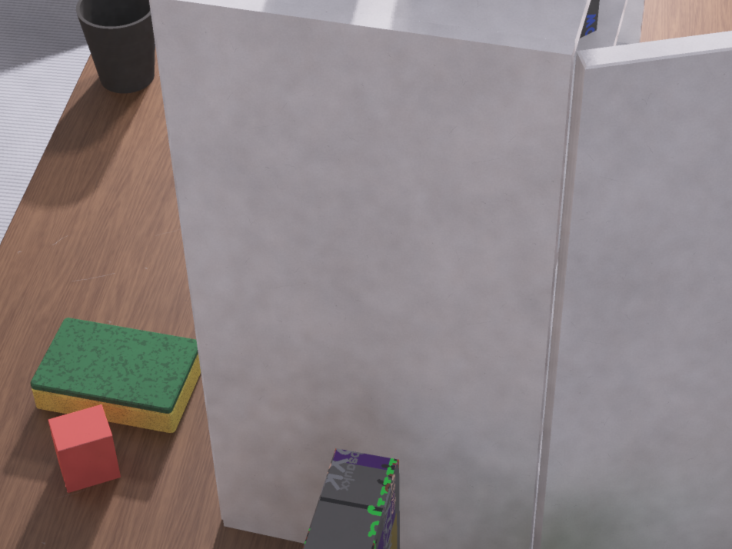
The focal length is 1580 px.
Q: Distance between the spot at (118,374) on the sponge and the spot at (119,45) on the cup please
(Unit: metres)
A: 0.357
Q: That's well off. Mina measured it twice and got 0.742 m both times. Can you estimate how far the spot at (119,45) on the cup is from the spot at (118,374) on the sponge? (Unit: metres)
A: 0.742
